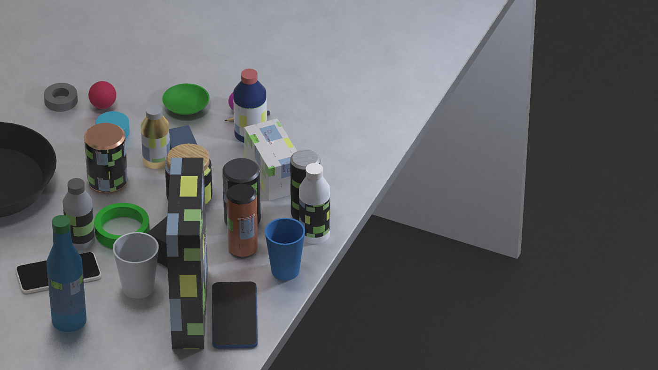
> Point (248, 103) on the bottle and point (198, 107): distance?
0.6 feet.
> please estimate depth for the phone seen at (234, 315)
16.1 feet.
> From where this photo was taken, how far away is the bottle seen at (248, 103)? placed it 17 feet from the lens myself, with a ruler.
17 feet.
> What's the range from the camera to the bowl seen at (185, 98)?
17.5 feet.
